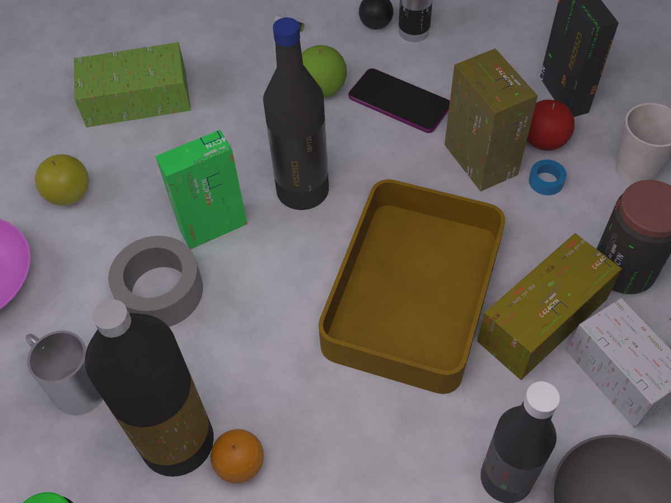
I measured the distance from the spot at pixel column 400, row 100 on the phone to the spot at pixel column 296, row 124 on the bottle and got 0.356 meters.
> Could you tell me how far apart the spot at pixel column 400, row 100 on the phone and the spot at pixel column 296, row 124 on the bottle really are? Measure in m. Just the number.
0.356
